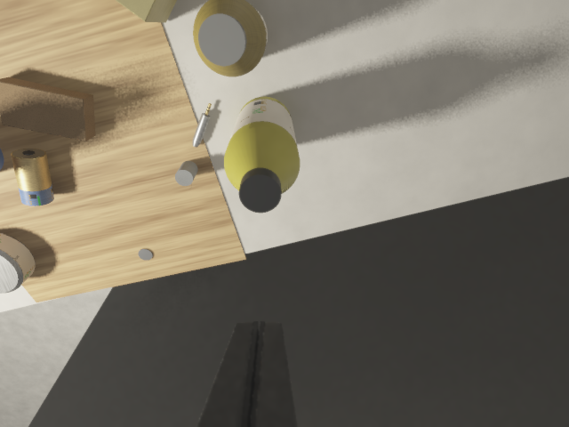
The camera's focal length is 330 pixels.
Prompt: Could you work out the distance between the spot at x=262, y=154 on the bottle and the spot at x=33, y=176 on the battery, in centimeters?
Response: about 30.4 cm

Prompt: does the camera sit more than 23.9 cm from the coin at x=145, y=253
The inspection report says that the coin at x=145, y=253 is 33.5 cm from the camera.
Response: yes

